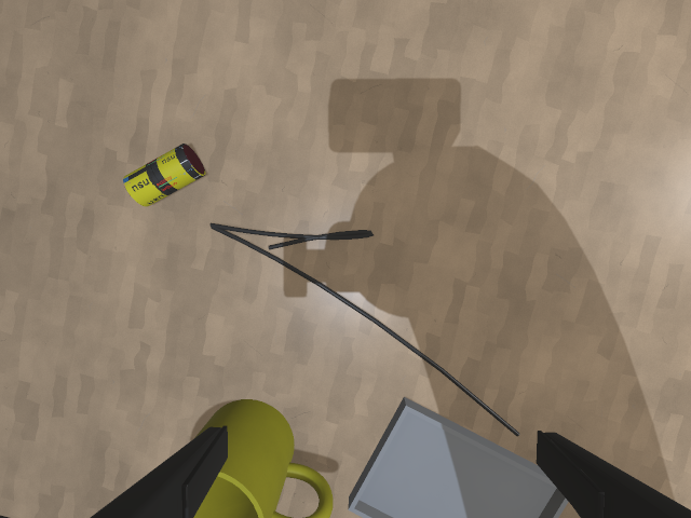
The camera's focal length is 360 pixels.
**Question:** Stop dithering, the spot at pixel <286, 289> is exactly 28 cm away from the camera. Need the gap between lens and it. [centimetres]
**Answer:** 28 cm

